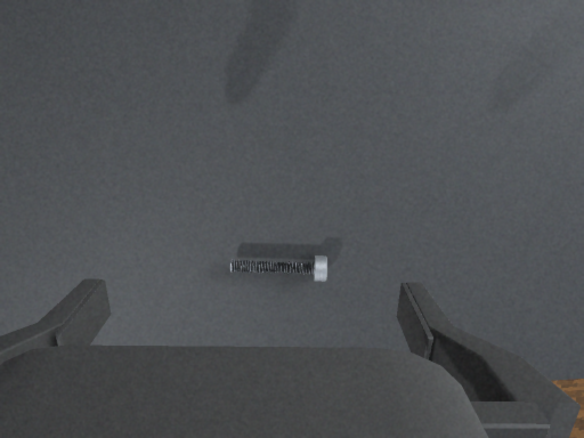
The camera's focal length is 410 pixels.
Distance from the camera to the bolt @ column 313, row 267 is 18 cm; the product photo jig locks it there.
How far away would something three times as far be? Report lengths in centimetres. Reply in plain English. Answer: That comes to 54 centimeters.
